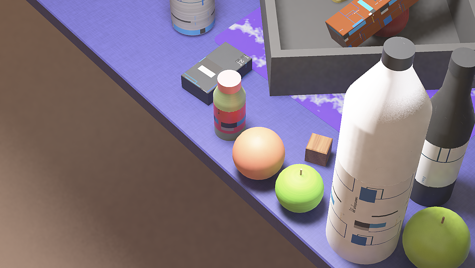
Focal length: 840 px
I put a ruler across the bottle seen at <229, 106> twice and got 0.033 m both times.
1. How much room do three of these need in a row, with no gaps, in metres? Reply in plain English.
That comes to 0.099 m.
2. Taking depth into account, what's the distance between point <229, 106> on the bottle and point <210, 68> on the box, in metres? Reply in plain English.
Straight line: 0.095 m.
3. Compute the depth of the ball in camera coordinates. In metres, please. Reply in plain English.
Depth: 0.821 m.
